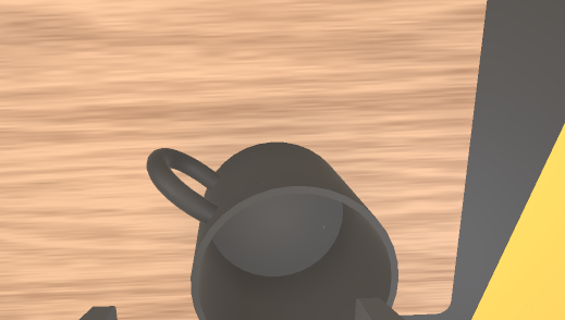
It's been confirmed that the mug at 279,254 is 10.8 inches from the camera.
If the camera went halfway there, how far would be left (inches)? Going by the figure you gave, it's 5.4 inches.
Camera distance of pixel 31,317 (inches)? 10.6 inches from the camera.
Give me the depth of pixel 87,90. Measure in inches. The camera is 9.5 inches from pixel 87,90.
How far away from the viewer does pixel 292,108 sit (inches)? The camera is 10.2 inches from pixel 292,108.
